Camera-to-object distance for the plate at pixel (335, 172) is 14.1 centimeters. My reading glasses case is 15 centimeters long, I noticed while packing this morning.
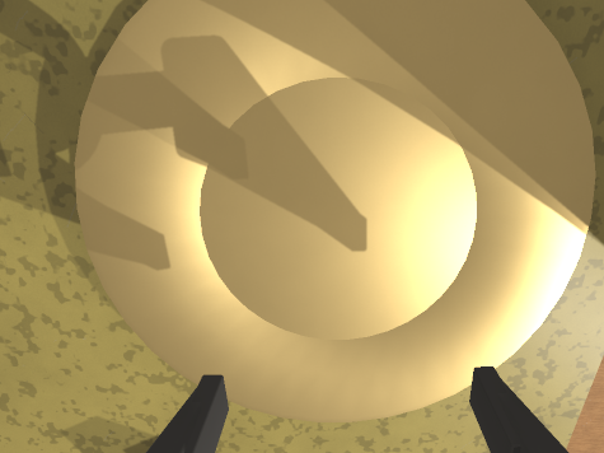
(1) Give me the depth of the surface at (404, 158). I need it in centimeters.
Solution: 13.7 centimeters
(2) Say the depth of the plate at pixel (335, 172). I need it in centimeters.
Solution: 14.1 centimeters
